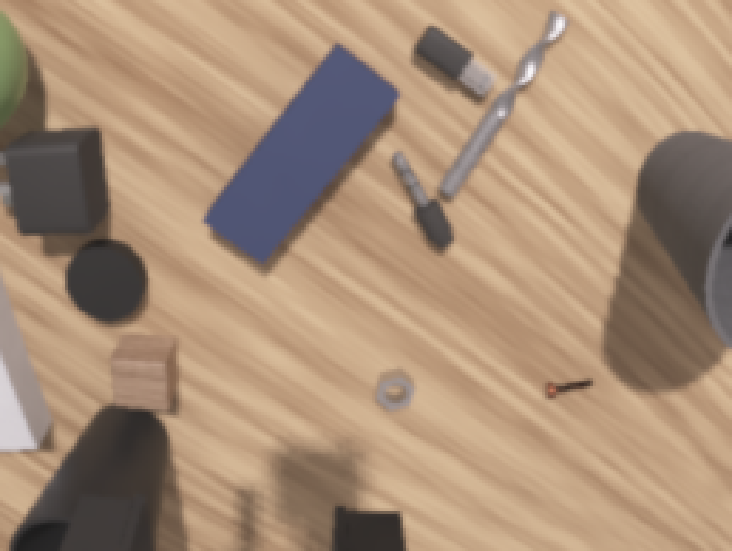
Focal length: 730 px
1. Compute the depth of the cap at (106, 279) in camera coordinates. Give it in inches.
Approx. 13.9 in
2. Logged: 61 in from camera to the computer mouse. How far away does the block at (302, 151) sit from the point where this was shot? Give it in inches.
Approx. 12.6 in
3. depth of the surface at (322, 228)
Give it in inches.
Approx. 14.1 in
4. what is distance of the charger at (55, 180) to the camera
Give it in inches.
Approx. 12 in
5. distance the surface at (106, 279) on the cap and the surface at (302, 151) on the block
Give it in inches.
Approx. 4.8 in
